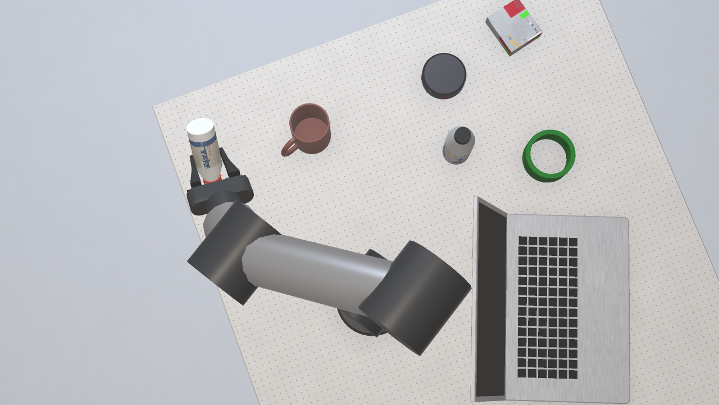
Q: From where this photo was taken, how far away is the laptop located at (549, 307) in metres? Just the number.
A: 2.13
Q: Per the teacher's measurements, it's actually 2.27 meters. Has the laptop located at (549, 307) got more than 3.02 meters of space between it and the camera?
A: no
